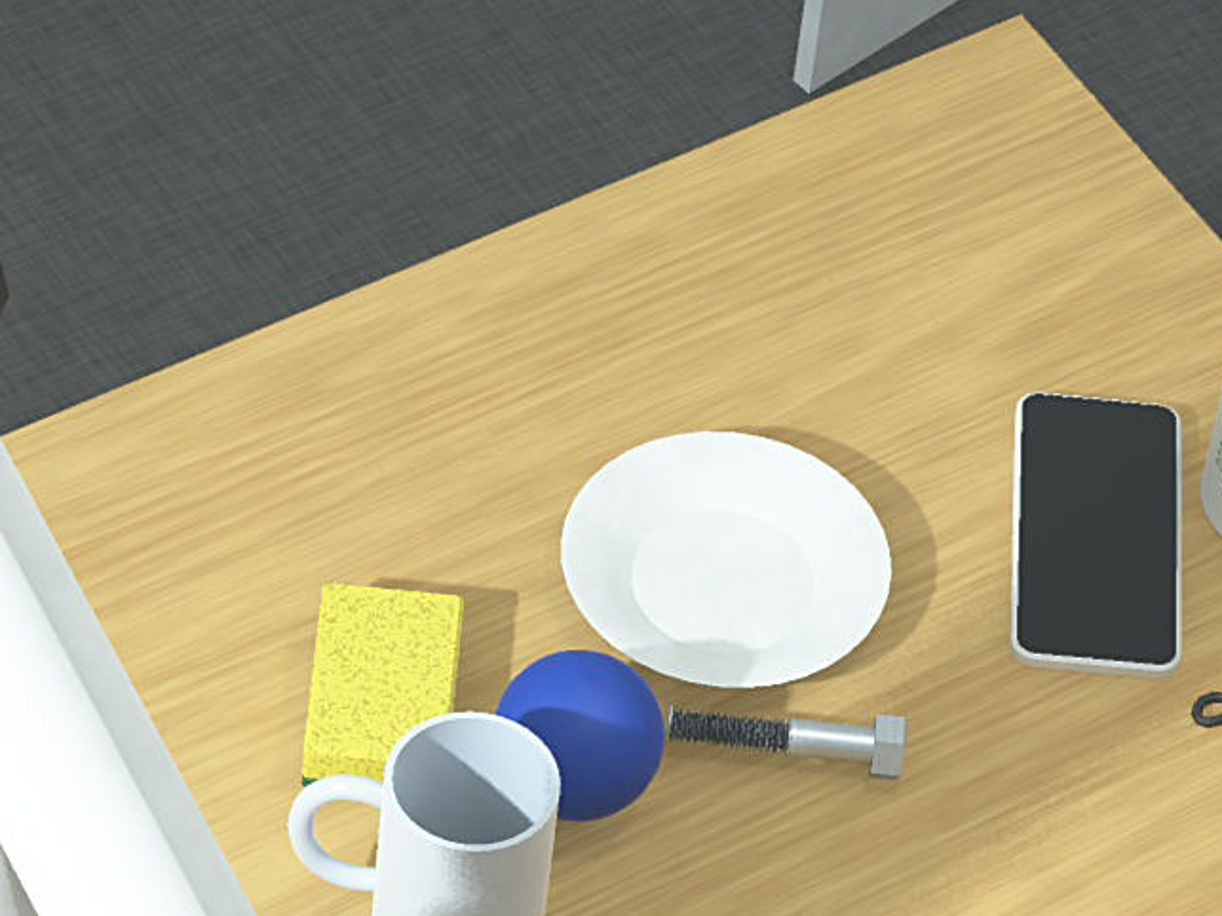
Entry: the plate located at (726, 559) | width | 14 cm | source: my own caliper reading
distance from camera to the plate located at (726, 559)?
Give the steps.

Real size = 14.0 cm (given)
Endpoints: (564, 536), (887, 582)
Apparent size = √((887 - 564)² + (582 - 536)²) = 326 px
Focal length ≈ 6830 px
Distance = focal length × real size / apparent size = 6830 × 14.0 / 326 = 293.3 cm
